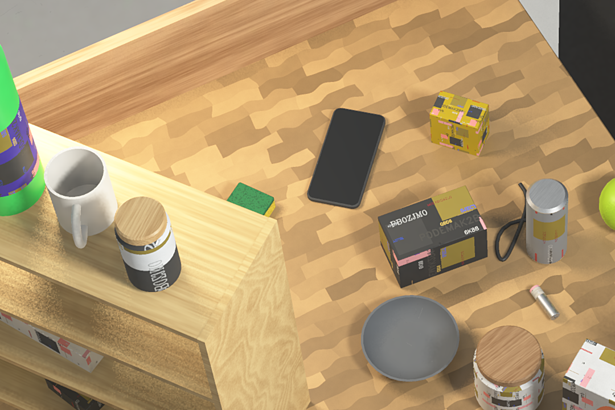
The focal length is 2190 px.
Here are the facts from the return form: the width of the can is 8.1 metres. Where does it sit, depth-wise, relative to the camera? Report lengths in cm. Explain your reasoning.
8.1 metres can't be right, so I'll go by the picture.
Real span ≈ 5.2 cm
Endpoints: (526, 221), (567, 221)
Apparent span = 567 − 526 = 41 px
Distance from the camera = focal length × real span / apparent span = 2190 × 5.2 / 41 = 277.8 cm
